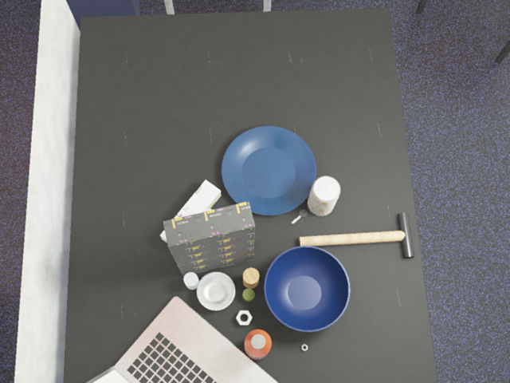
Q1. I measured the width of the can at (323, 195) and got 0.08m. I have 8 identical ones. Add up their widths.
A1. That would be 0.64m.

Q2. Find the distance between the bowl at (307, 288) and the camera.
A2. 1.92m.

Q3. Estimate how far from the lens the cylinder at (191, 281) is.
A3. 1.87m from the camera.

